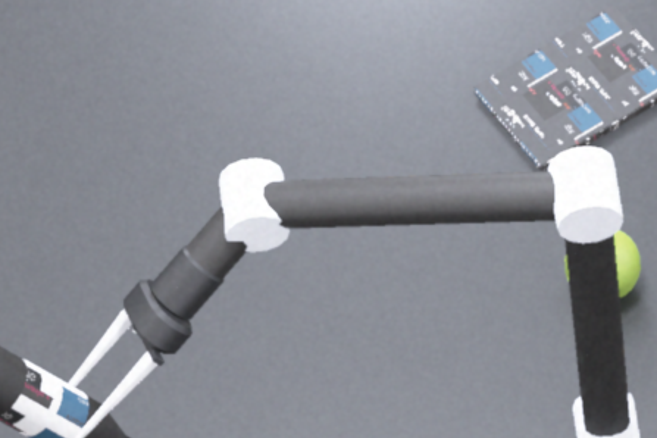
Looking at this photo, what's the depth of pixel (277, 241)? 455 cm
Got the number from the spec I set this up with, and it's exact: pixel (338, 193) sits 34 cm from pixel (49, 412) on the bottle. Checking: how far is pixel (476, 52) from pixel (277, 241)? 67 cm
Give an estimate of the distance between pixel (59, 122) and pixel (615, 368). 79 cm
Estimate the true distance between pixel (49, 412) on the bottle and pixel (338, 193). 34 cm
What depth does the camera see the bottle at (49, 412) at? 456 cm
